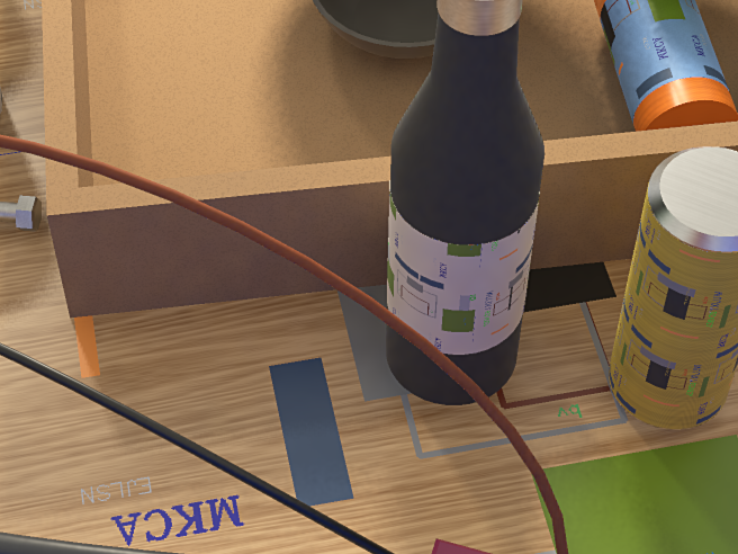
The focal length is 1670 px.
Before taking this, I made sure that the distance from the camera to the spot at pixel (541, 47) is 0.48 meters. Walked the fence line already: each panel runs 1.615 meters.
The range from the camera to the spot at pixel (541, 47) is 0.48 meters.
